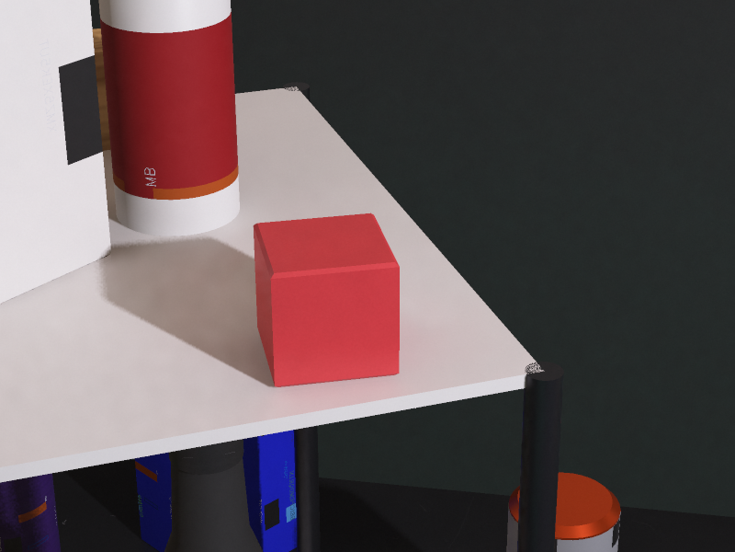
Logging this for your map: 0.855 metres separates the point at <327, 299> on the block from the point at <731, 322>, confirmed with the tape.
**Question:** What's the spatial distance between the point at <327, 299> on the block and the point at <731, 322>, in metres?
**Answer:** 0.855 metres

